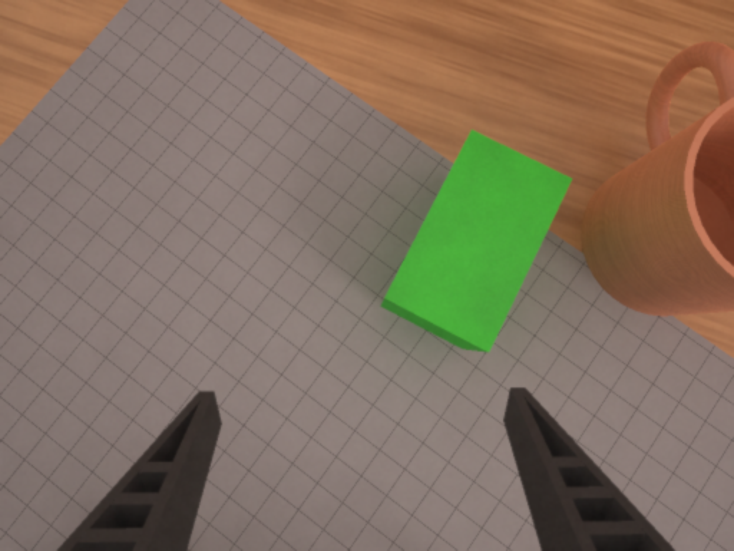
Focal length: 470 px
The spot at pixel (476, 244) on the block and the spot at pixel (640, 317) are 4.5 inches apart.
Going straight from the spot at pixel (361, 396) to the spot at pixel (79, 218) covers 7.1 inches.
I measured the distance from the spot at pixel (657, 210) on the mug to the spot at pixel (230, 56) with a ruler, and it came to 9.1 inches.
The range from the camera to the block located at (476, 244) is 7.8 inches.
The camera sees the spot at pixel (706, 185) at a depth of 9.9 inches.
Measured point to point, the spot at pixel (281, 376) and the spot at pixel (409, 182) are 4.9 inches apart.
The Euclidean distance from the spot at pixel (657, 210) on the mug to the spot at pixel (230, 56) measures 9.1 inches.
